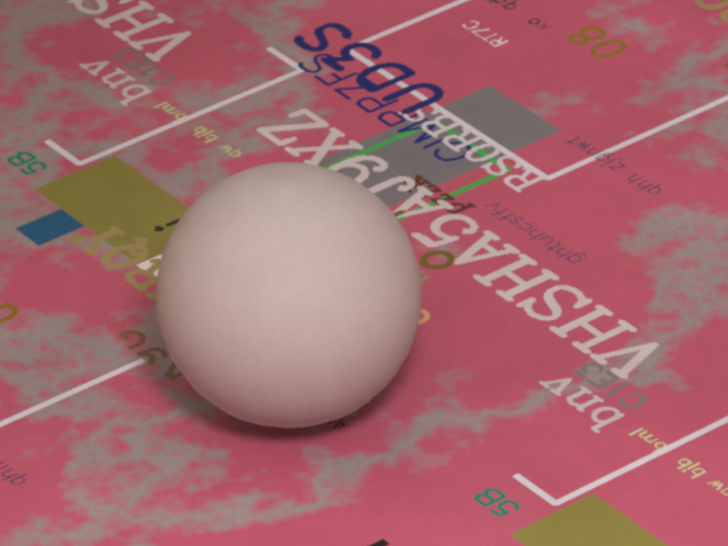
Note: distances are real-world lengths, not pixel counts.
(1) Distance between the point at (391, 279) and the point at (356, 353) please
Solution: 2 centimetres
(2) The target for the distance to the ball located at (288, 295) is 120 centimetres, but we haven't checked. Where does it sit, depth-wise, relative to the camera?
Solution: 124 centimetres
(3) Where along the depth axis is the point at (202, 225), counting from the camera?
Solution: 125 centimetres
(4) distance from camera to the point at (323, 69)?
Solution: 143 centimetres
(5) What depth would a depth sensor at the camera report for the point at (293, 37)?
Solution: 144 centimetres
